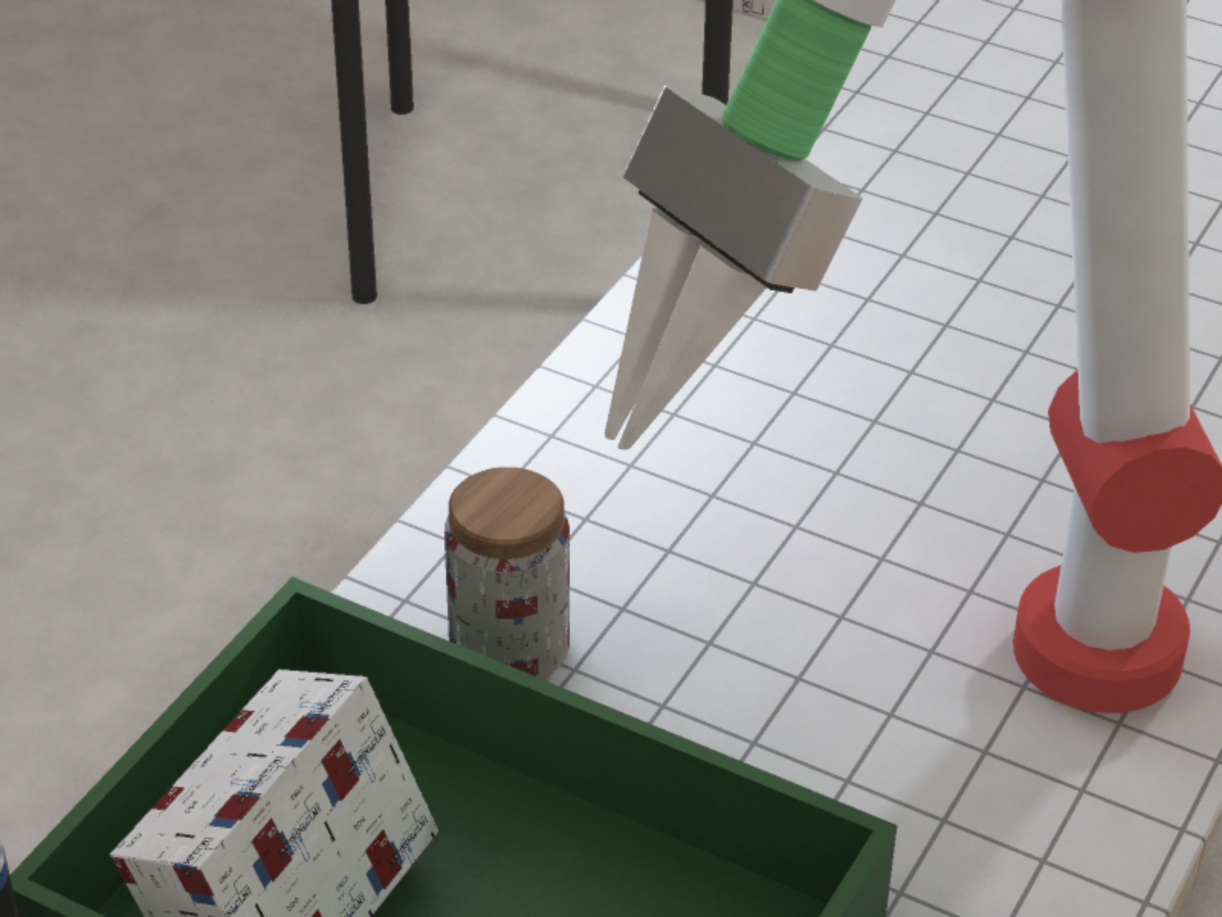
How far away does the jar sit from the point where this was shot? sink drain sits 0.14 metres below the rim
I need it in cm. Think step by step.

Real size ≈ 7.0 cm
Edges: (446, 572), (568, 572)
Apparent size = 568 - 446 = 122 px
Focal length ≈ 2560 px
Distance from the camera = focal length × real size / apparent size = 2560 × 7.0 / 122 = 146.9 cm
